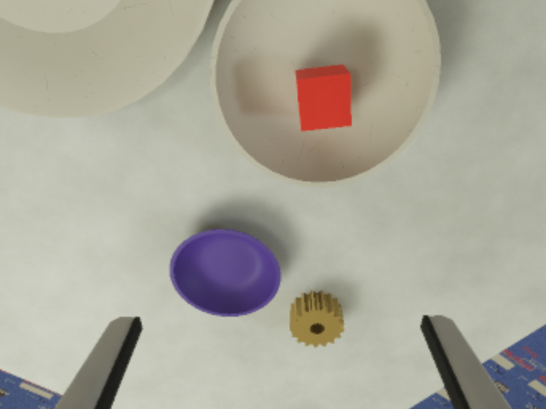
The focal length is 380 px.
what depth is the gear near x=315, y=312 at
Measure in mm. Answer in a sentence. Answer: The depth is 277 mm.
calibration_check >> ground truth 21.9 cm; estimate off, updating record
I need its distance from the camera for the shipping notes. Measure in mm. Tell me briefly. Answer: 219 mm from the camera.
